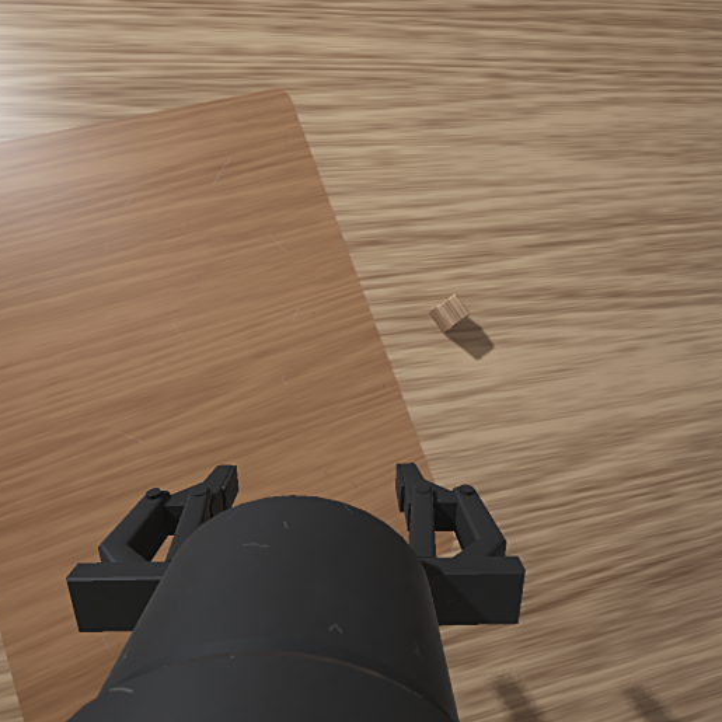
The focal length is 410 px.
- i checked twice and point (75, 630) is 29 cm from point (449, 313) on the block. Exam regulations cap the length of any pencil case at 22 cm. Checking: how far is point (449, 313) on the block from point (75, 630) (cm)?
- 29 cm
